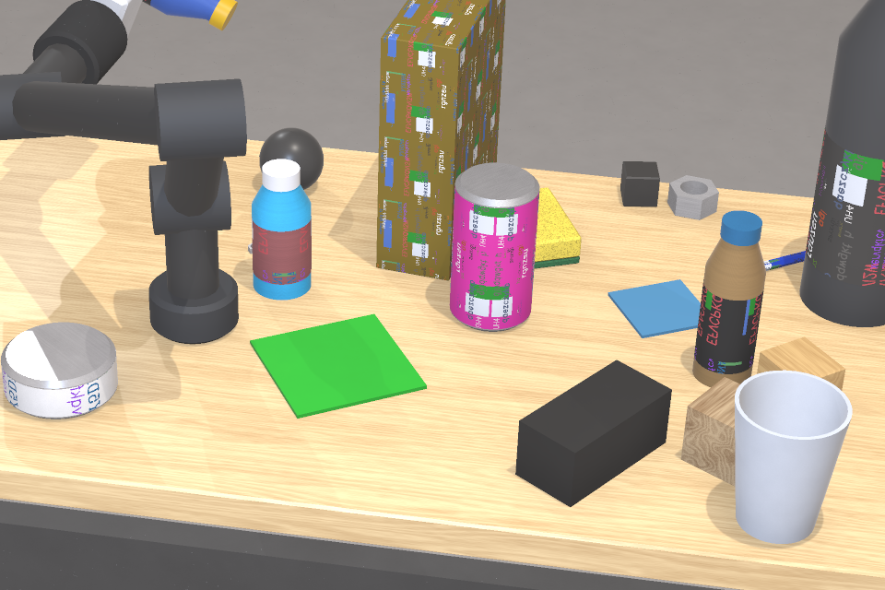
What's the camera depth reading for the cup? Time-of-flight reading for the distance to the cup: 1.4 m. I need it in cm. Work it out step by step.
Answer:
Distance from the camera ≈ 140.0 cm (your figure)
Answer: 140.0 cm
